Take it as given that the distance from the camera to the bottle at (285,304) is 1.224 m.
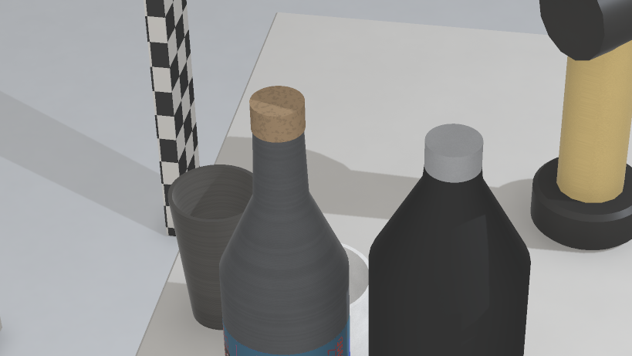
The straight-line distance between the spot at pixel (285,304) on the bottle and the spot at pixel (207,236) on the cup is 0.29 m.
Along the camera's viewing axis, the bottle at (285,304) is 1.224 m out.
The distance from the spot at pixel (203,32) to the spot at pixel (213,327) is 2.781 m.
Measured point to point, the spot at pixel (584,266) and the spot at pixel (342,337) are 0.456 m apart.
